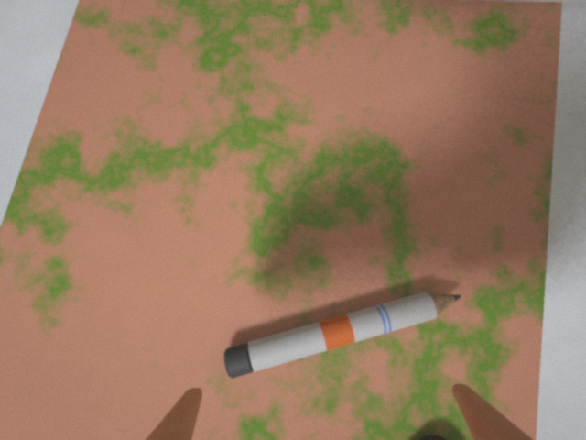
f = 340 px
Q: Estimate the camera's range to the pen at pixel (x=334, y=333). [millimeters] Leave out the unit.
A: 127
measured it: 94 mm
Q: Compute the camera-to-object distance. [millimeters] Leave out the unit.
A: 94
